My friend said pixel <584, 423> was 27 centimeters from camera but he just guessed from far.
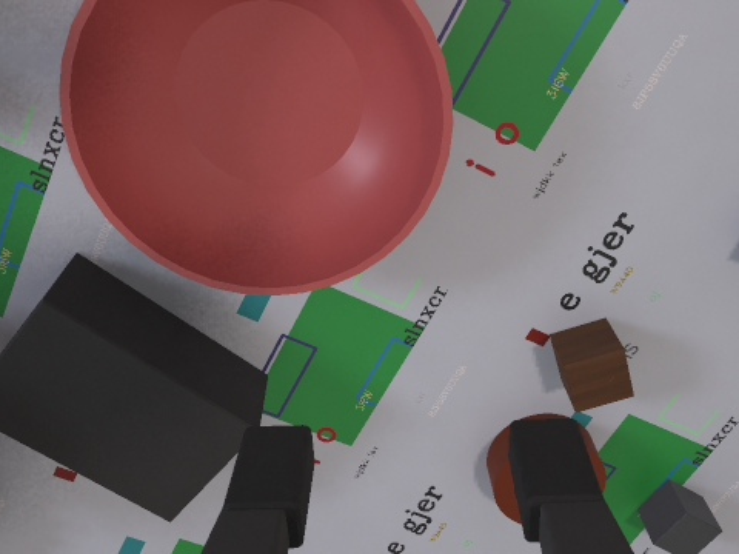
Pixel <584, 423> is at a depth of 34 centimeters.
